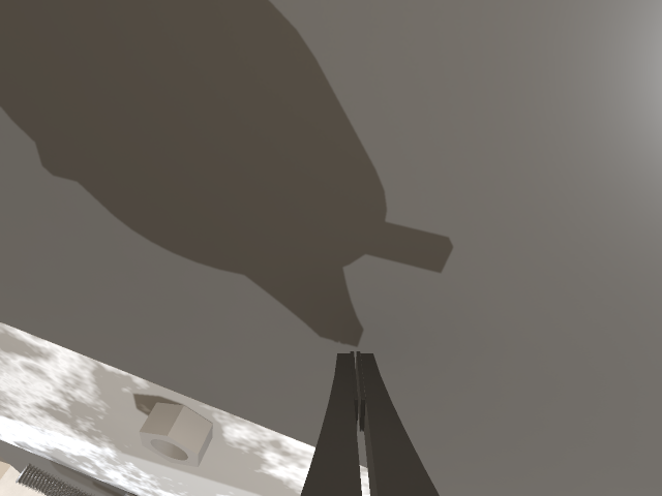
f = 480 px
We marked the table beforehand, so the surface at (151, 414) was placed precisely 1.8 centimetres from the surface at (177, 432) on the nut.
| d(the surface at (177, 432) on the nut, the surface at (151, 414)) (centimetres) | 1.8 |
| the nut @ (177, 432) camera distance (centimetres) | 21.2 |
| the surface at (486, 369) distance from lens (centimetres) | 14 |
